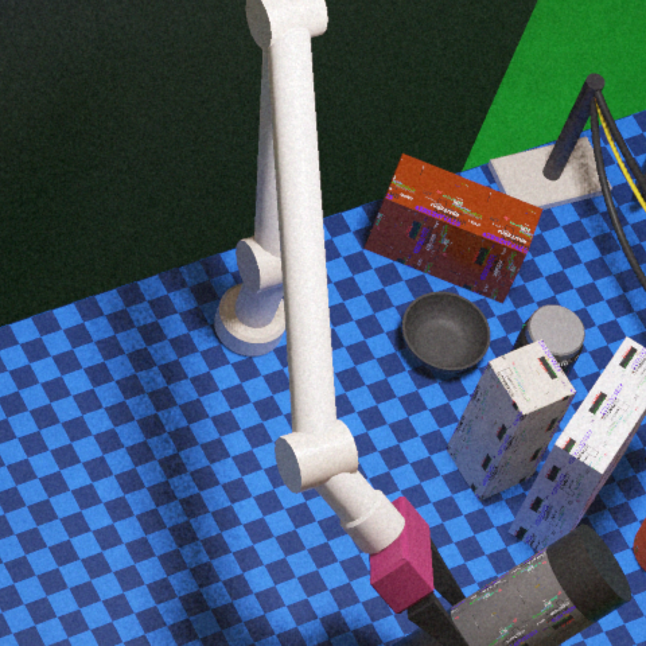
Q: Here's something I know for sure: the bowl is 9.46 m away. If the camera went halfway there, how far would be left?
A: It works out to 4.73 m.
